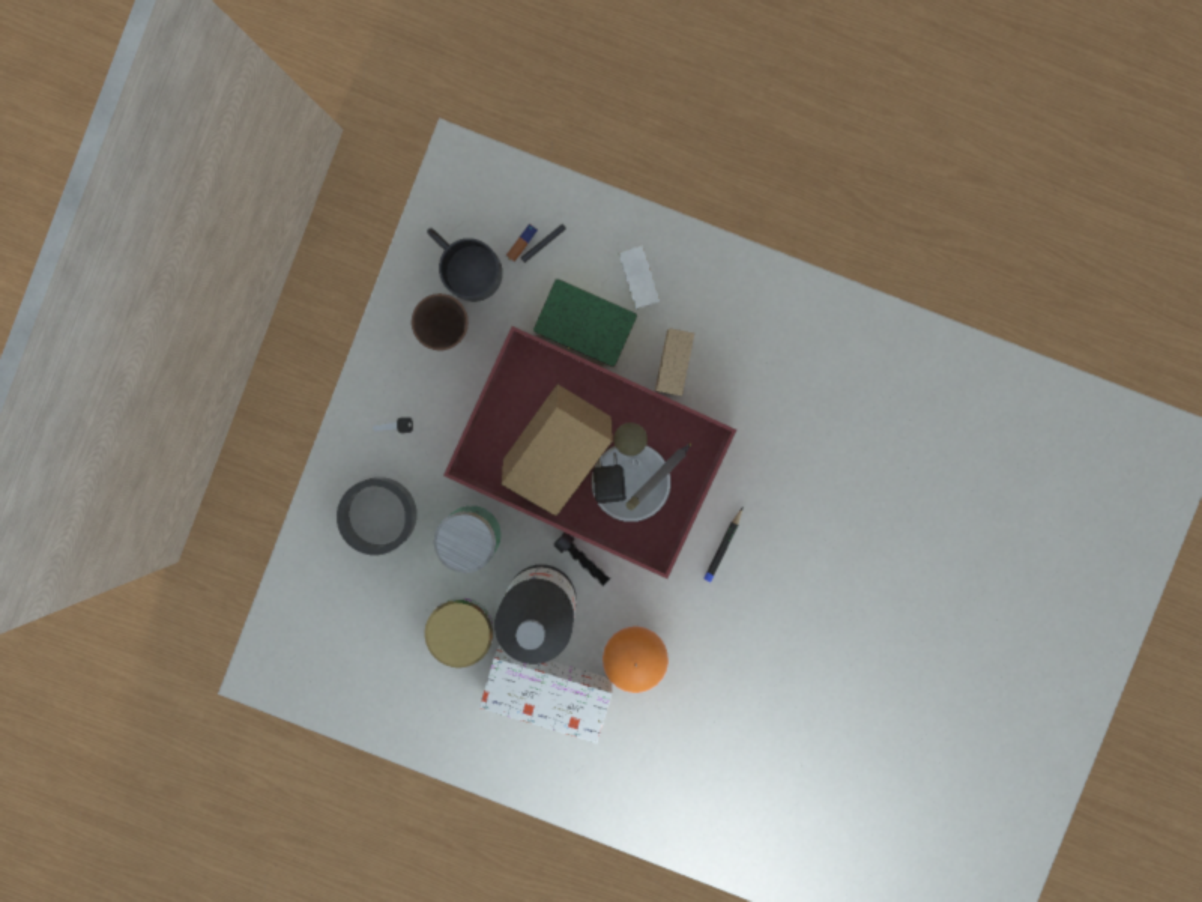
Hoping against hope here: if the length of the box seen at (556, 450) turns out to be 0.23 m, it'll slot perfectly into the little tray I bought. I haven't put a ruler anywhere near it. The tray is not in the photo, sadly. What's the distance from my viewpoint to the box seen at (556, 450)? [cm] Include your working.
Real size ≈ 13.8 cm
Edge pixels: (523, 497), (590, 404)
Size in the image = √((590 - 523)² + (497 - 404)²) = 115 px
Focal length ≈ 1660 px
Distance from the camera = focal length × real size / size in the image = 1660 × 13.8 / 115 = 199.2 cm
